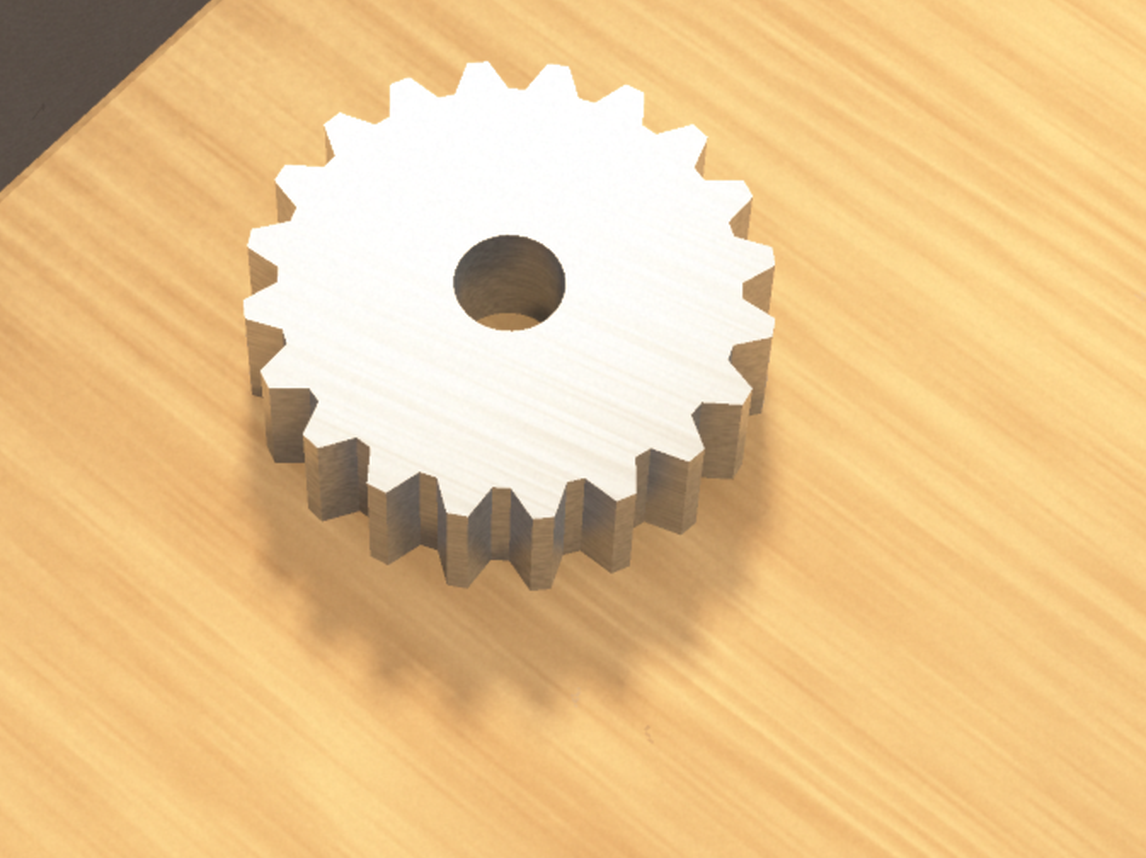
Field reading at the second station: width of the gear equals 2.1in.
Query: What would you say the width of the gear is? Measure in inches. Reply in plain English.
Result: Width-wise, the gear comes in at 2.1in.
